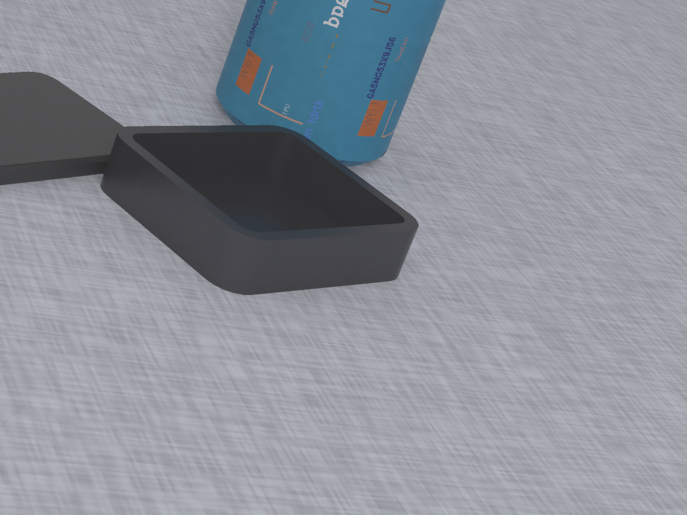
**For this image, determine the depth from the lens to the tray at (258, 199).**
Somewhere near 76.6 cm.

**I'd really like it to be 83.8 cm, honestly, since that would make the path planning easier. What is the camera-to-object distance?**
The tray at (258, 199) sits about 76.6 cm away.

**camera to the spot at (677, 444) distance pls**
70.6 cm, roughly.

